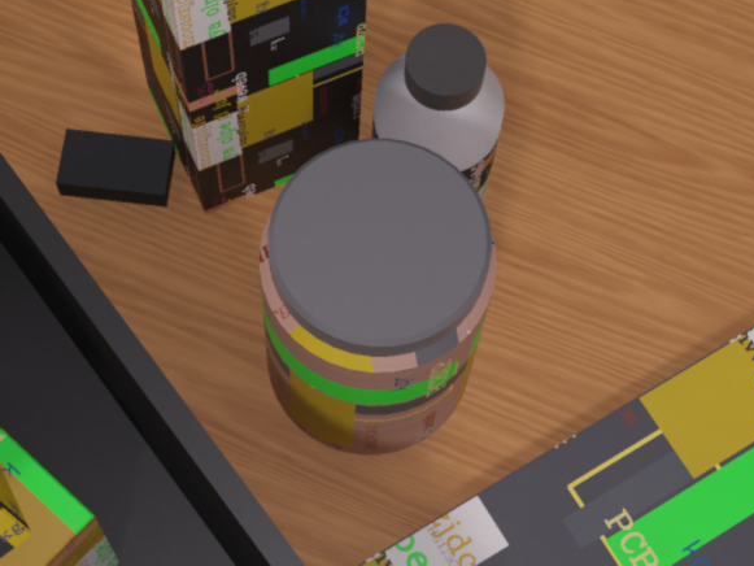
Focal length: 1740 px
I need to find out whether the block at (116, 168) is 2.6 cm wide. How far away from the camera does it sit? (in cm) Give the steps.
Physical size ≈ 2.8 cm
Opposite edges: (112, 201), (119, 135)
Apparent size = √((119 − 112)² + (201 − 135)²) = 66 px
Distance from the camera = focal length × physical size / apparent size = 1740 × 2.8 / 66 = 73.8 cm
